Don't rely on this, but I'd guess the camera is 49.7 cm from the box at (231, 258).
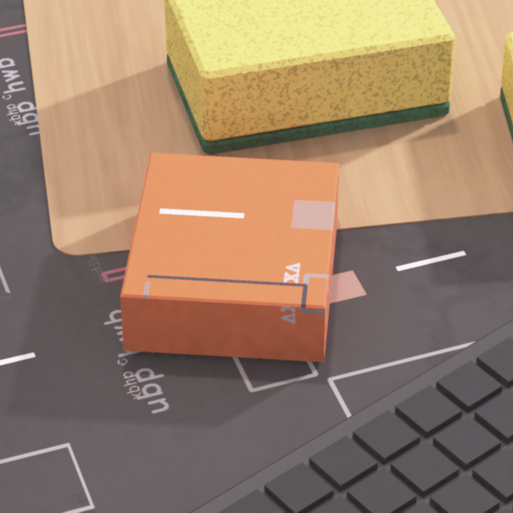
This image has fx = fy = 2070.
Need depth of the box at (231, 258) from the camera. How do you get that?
Real span ≈ 7.3 cm
Opposite edges: (129, 250), (333, 262)
Span in the image = √((333 - 129)² + (262 - 250)²) = 204 px
Distance = focal length · real span / span in the image = 2070 · 7.3 / 204 = 74.1 cm
